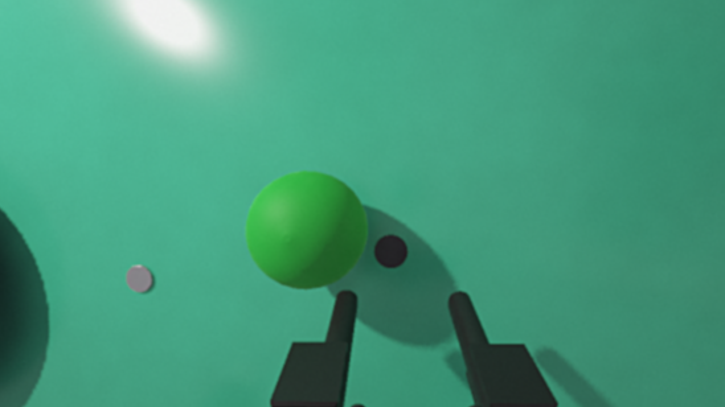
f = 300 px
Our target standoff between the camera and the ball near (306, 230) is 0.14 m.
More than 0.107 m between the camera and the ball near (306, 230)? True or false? True
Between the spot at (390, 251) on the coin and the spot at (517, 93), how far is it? Approximately 0.131 m
